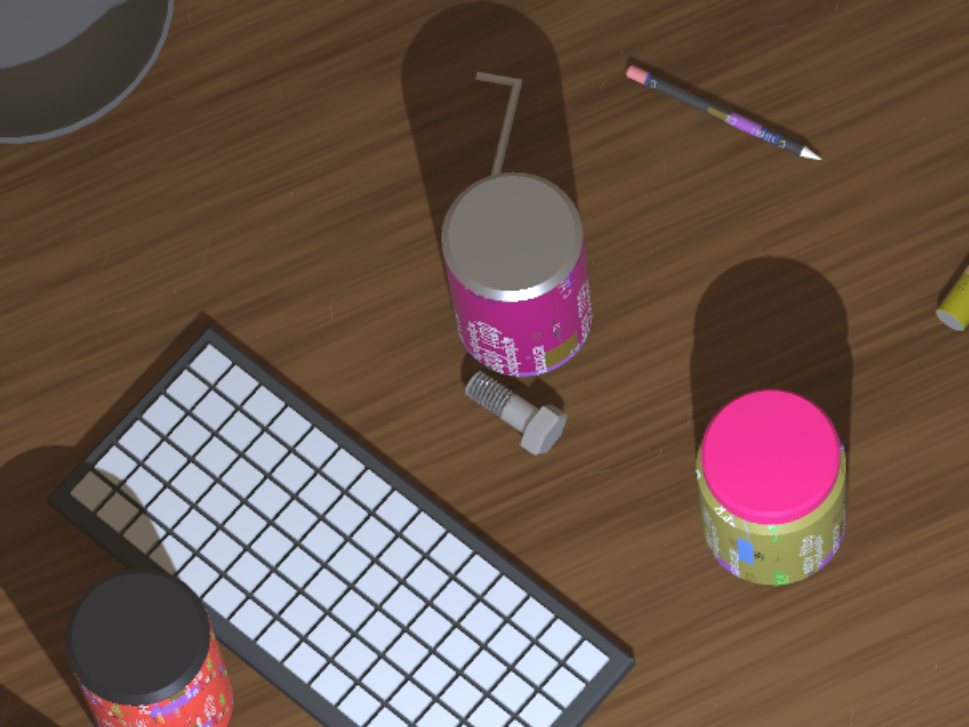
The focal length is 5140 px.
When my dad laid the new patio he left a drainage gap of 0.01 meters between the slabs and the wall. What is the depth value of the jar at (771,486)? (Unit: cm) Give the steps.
True size ≈ 7.6 cm
Edges: (697, 486), (845, 486)
Size in pixels = 845 - 697 = 148 px
Depth = focal length · true size / size in pixels = 5140 · 7.6 / 148 = 263.9 cm
